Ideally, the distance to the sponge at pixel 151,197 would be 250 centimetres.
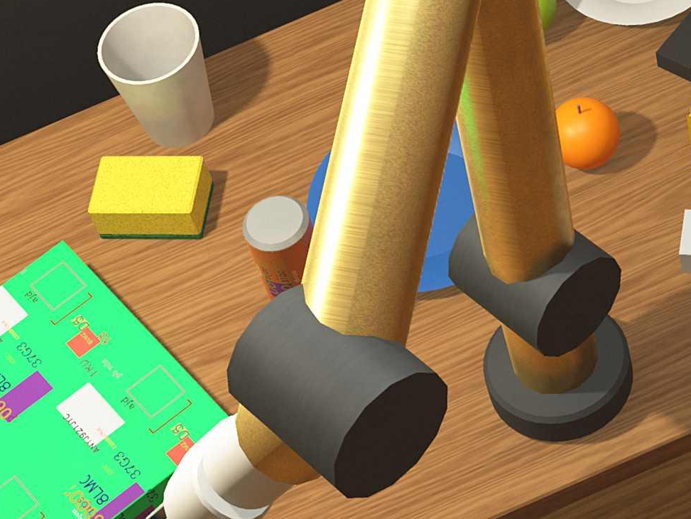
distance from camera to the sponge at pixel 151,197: 206 centimetres.
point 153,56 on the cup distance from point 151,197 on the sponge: 15 centimetres.
